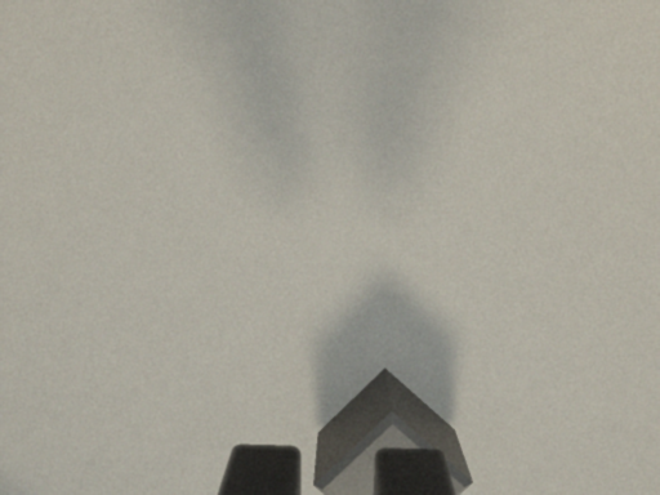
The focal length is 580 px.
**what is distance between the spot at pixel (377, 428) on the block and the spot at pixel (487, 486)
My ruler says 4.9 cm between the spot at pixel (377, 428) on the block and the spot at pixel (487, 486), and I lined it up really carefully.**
4.9 cm

